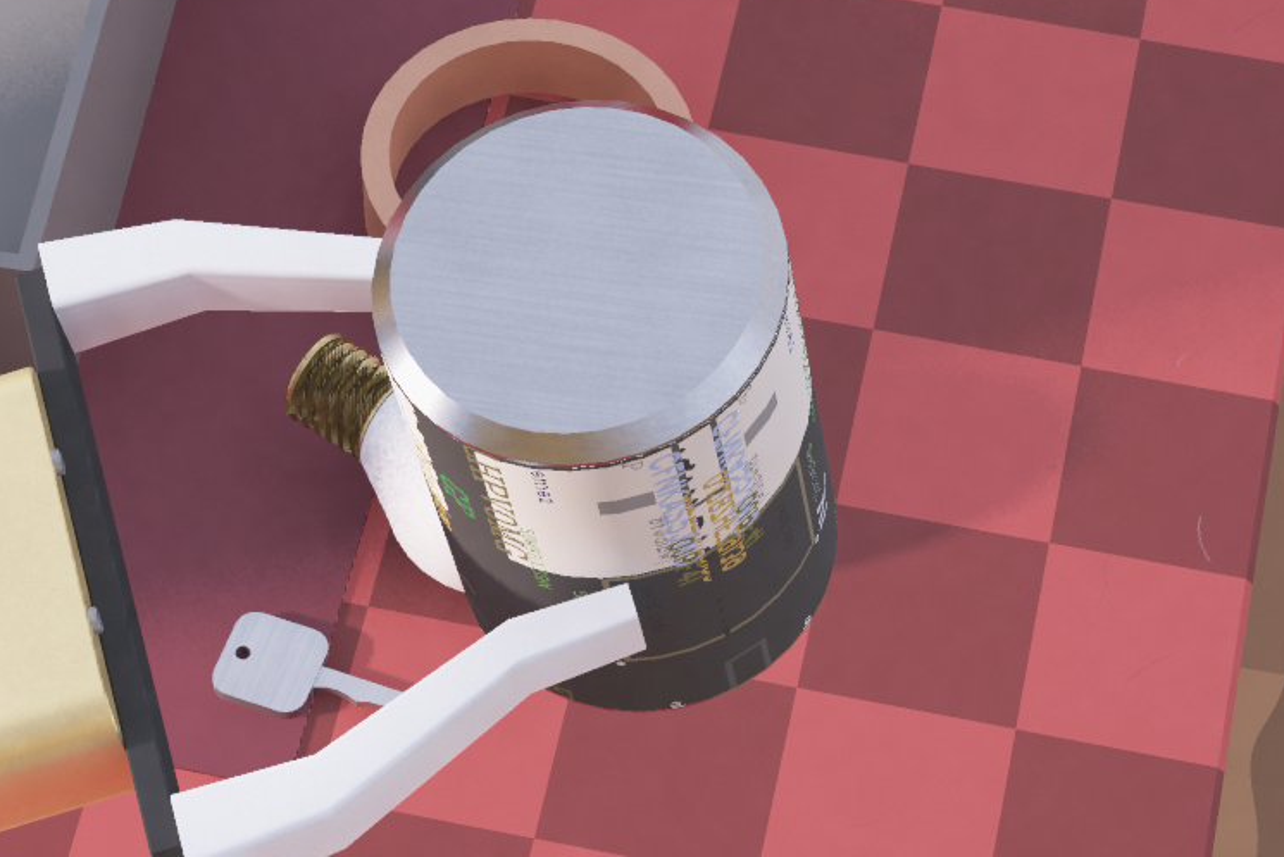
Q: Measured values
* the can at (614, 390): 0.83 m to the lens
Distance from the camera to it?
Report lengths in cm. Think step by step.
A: Distance from the camera ≈ 83.0 cm (as stated)
No estimate is needed, so the answer is 83.0 cm.
